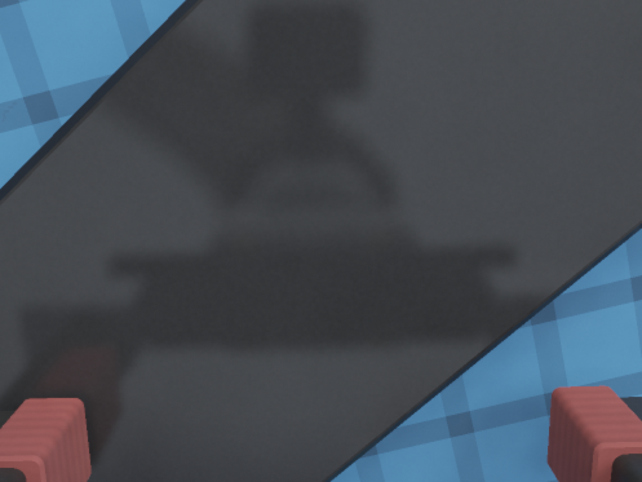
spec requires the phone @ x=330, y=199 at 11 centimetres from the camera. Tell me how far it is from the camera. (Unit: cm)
9.9 cm

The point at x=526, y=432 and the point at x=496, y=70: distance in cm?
6.5 cm

